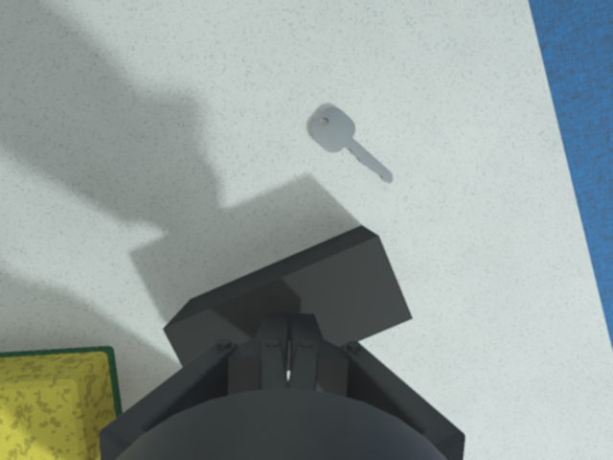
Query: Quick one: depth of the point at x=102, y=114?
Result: About 174 mm.
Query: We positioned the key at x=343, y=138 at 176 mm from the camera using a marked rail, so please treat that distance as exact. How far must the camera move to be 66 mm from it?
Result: That comes to 110 mm.
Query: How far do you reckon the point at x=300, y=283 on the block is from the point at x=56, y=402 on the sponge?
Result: Straight line: 125 mm.
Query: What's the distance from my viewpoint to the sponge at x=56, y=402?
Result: The camera is 157 mm from the sponge at x=56, y=402.
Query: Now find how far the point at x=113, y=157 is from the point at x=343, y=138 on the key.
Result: 119 mm
